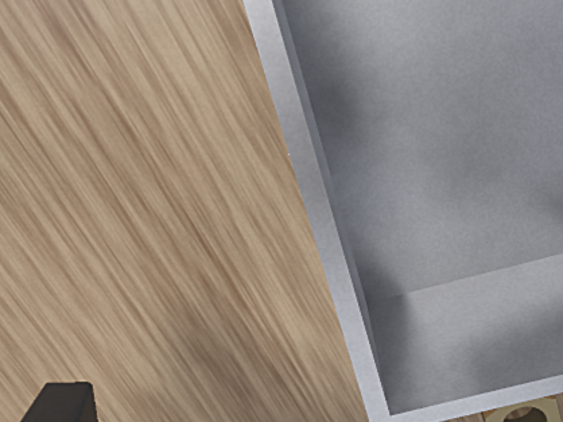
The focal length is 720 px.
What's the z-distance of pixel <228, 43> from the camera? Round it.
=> 16 cm
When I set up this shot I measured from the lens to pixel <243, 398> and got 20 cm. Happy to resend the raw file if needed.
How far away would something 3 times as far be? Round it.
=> 60 cm
